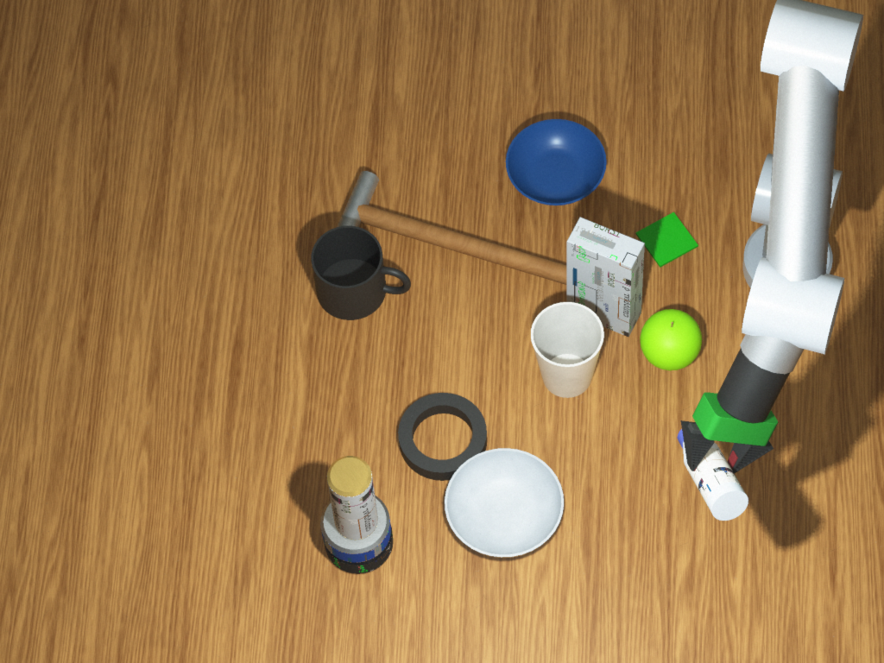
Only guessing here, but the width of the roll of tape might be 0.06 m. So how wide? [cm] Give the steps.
Depth ≈ 360.0 cm
Edge pixels: (405, 462), (475, 405)
Span in pixels = sqrt((475 - 405)^2 + (462 - 405)^2) = 90 px
Focal length ≈ 2870 px
Physical span = depth * span in pixels / focal length = 360.0 * 90 / 2870 = 11.3 cm
